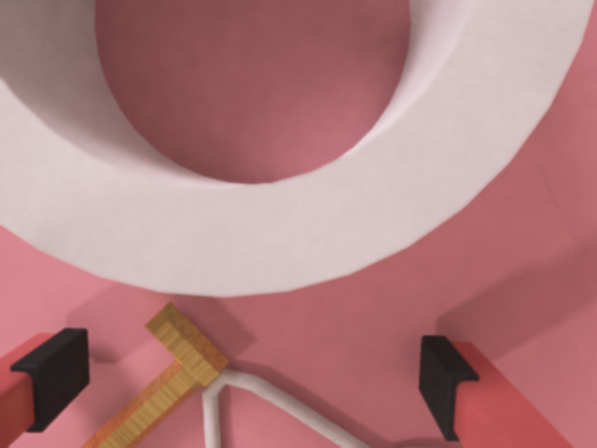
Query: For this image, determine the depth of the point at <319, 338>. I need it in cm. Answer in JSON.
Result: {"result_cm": 11.8}
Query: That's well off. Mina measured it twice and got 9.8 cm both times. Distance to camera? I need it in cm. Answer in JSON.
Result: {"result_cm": 9.8}
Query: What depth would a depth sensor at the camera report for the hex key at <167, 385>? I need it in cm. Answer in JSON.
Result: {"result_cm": 9.2}
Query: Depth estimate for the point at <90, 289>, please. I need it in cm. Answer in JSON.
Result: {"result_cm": 9.7}
